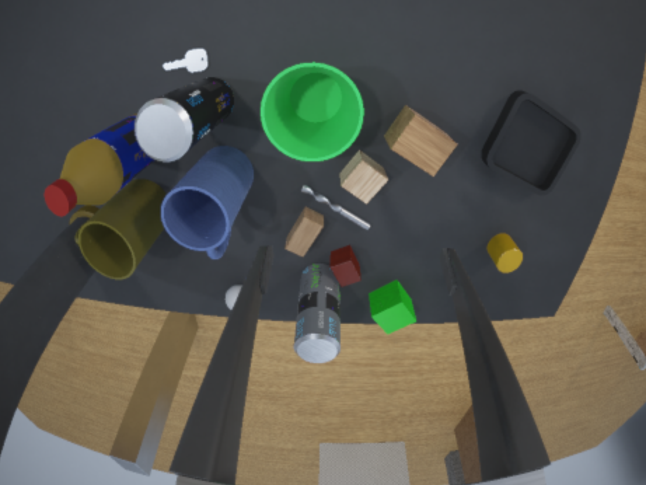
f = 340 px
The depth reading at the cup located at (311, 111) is 35 cm.
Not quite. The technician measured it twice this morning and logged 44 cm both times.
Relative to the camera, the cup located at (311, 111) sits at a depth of 44 cm.
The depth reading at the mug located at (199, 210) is 46 cm.
